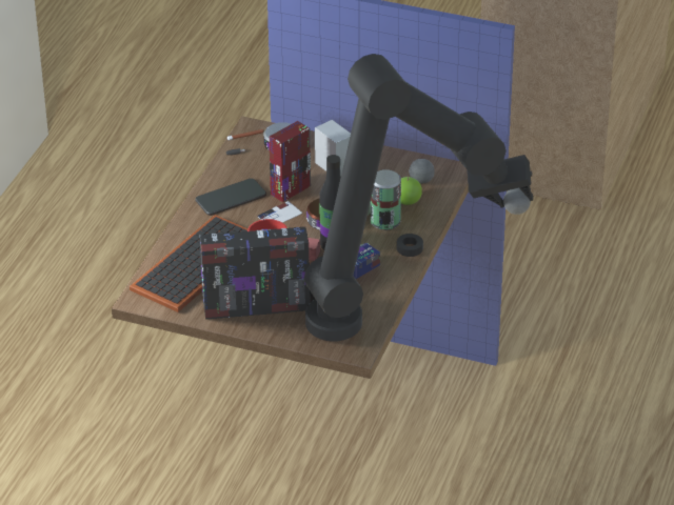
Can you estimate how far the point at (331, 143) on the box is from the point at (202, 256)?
approximately 0.57 metres
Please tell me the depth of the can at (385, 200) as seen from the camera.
approximately 5.04 metres
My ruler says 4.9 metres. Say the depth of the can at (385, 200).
4.9 metres
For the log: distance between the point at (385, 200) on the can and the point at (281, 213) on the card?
approximately 0.25 metres
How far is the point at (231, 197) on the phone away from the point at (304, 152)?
approximately 0.19 metres
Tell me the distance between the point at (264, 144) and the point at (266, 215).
approximately 0.25 metres
